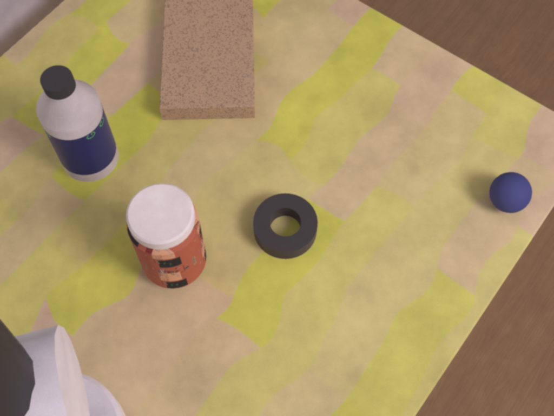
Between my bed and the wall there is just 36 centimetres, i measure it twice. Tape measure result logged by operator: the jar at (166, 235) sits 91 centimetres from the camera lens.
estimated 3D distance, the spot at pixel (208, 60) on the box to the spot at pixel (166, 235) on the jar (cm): 37
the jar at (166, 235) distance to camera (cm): 91
